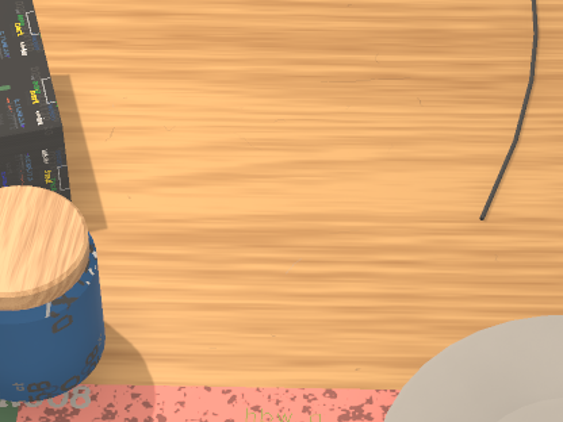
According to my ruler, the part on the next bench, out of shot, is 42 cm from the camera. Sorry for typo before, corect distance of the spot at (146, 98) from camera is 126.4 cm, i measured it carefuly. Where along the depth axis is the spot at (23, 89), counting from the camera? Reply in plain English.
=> The camera is 115.4 cm from the spot at (23, 89).
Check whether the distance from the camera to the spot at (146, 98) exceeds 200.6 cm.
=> no
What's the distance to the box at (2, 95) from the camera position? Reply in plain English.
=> 115 cm.
